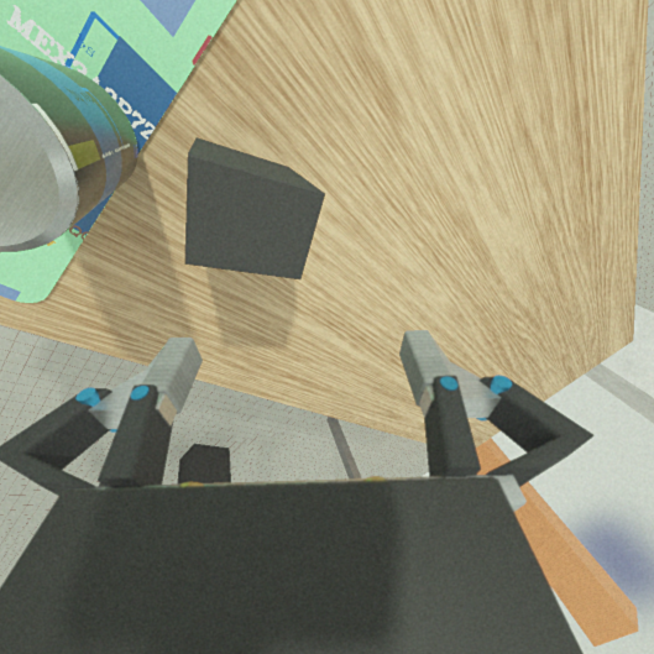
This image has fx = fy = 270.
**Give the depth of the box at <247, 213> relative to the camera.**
14.3 centimetres

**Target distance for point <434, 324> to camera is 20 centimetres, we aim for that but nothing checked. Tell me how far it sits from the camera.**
42.1 centimetres

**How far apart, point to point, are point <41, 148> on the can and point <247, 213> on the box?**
7.8 centimetres

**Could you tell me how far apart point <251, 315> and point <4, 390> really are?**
159.3 centimetres

